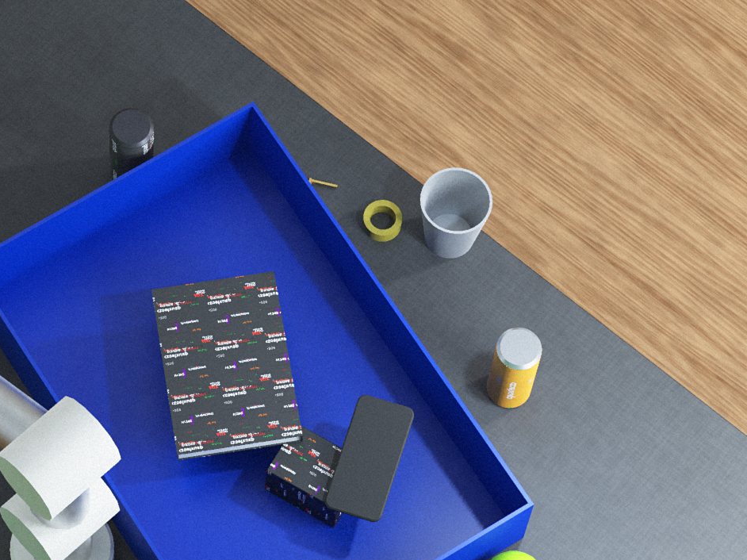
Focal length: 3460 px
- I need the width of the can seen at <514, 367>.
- 0.05 meters
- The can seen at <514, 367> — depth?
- 4.02 meters
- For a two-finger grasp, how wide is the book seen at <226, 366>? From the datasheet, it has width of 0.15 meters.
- 0.15 meters
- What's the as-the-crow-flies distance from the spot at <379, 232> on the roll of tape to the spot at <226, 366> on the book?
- 0.29 meters
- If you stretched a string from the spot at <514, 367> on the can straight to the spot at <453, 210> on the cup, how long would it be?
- 0.29 meters
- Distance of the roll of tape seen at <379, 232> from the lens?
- 4.31 meters
